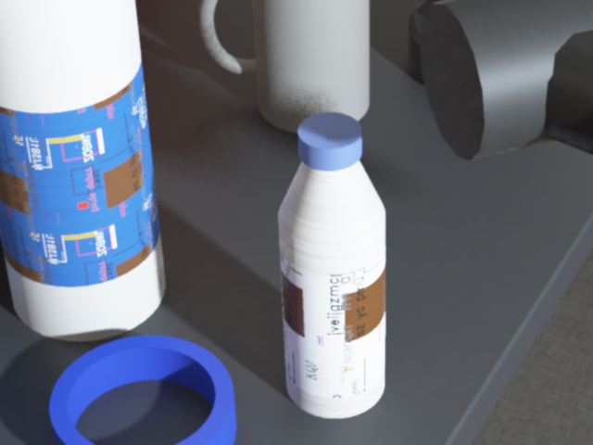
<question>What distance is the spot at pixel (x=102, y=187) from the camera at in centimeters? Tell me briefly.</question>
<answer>Measured from the camera, the spot at pixel (x=102, y=187) is 84 cm away.</answer>
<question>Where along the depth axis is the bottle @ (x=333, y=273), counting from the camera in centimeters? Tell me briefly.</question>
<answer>The camera is separated from the bottle @ (x=333, y=273) by 78.6 cm.</answer>
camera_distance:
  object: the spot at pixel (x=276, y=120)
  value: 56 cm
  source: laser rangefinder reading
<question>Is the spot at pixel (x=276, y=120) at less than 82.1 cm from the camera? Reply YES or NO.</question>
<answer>YES.</answer>
